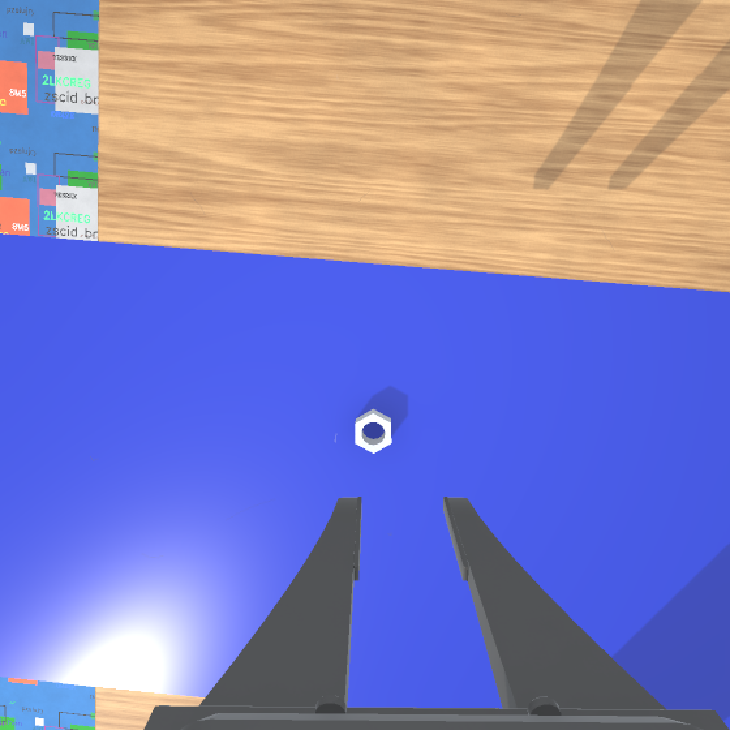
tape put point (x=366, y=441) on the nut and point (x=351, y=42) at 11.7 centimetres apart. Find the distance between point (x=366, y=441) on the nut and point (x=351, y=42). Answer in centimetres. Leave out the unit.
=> 11.7
